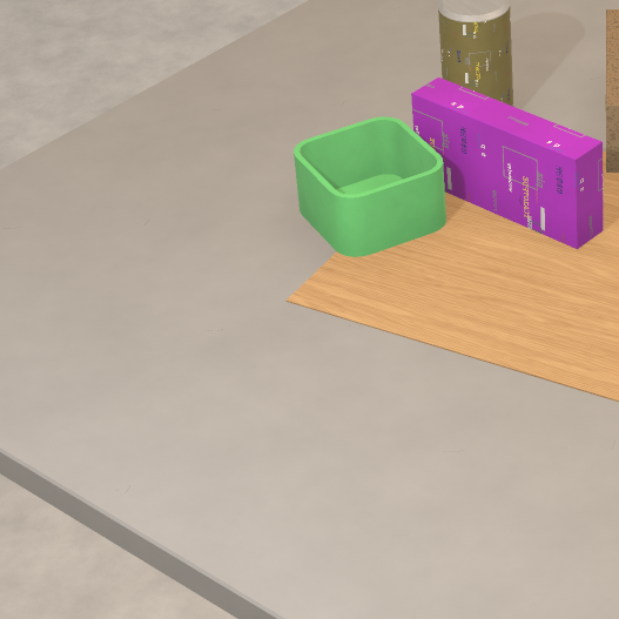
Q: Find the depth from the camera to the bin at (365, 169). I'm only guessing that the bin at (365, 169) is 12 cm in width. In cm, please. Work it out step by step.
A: True size ≈ 13.1 cm
Edges: (299, 209), (441, 163)
Apparent size = sqrt((441 - 299)^2 + (209 - 163)^2) = 149 px
Focal length ≈ 2090 px
Distance from the camera = focal length * true size / apparent size = 2090 * 13.1 / 149 = 183.8 cm
